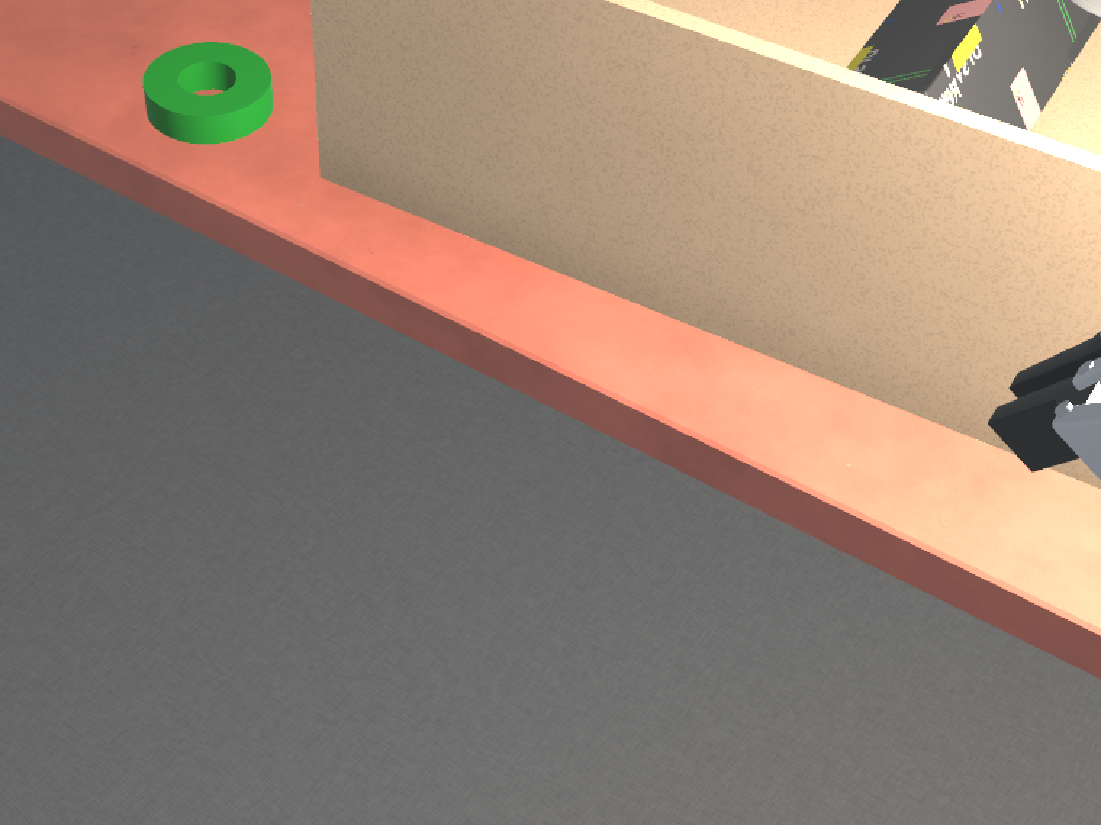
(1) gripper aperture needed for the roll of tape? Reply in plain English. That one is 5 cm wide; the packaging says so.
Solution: No need to estimate: it's 5 cm.
